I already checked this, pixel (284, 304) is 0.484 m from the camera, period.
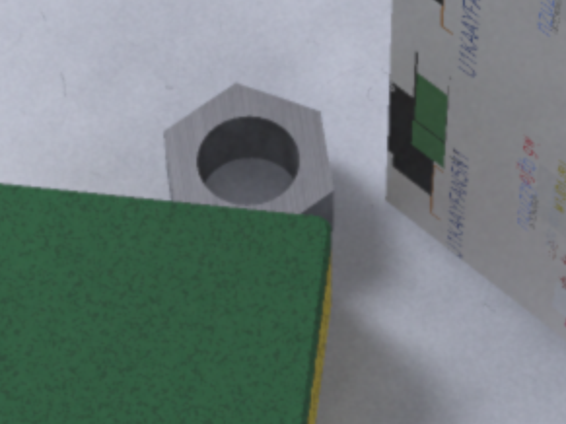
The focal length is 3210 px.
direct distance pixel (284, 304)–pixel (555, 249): 0.042 m
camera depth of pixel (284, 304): 0.484 m
